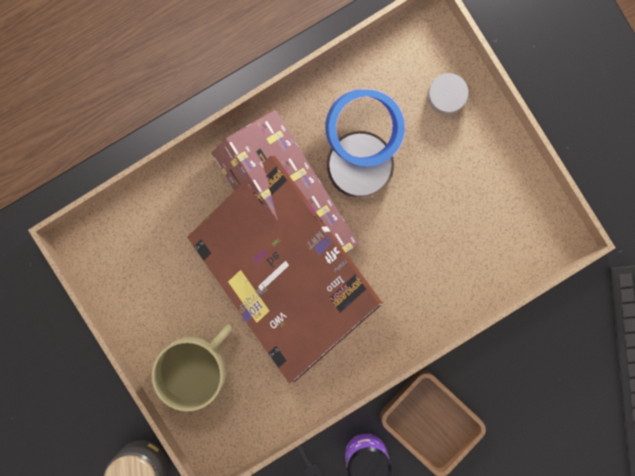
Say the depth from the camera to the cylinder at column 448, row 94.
about 1.98 m
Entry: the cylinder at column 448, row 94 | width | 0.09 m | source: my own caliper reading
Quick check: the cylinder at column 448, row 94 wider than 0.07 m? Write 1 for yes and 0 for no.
1
